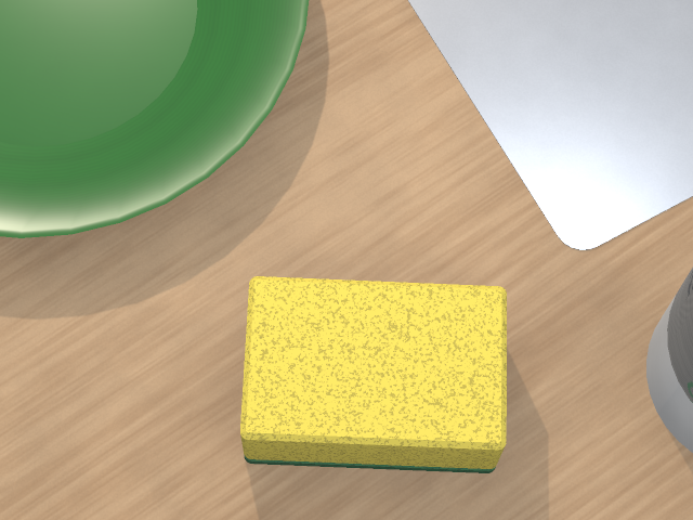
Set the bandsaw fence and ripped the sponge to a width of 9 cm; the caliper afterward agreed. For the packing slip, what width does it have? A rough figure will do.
9 cm wide.
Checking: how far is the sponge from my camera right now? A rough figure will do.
57 cm.
